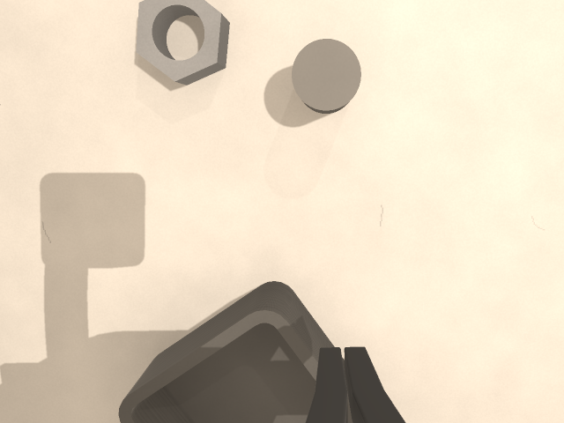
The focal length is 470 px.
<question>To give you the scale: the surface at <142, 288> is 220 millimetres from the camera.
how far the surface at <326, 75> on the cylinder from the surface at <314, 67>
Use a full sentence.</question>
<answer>A string stretched from the surface at <326, 75> on the cylinder to the surface at <314, 67> would measure 5 millimetres.</answer>
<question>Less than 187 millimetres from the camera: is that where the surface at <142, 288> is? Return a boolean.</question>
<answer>false</answer>
